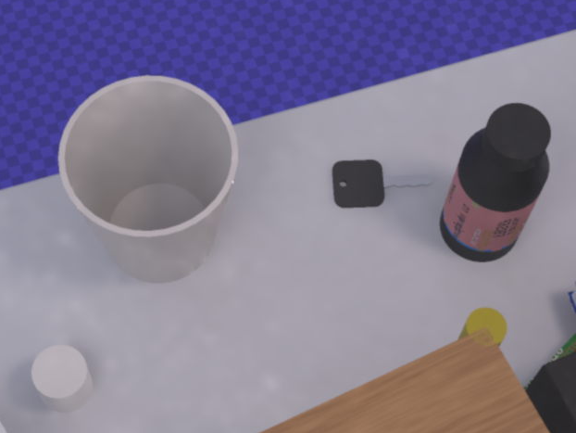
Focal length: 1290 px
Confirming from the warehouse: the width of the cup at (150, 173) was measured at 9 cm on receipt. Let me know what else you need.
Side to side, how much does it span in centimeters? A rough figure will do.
9 cm
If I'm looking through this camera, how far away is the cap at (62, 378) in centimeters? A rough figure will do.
68 cm
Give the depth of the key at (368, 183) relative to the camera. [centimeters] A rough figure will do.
75 cm
